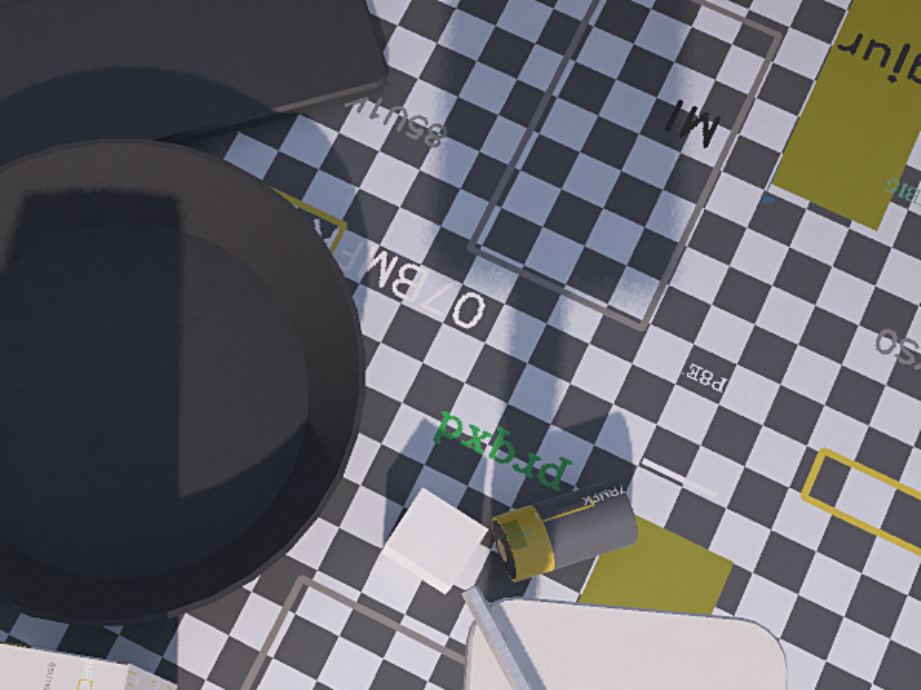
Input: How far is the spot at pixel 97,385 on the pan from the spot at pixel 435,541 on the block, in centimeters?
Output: 19 centimeters
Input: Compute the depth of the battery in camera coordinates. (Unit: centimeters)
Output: 57 centimeters
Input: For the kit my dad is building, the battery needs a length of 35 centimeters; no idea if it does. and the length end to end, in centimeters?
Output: 6 centimeters
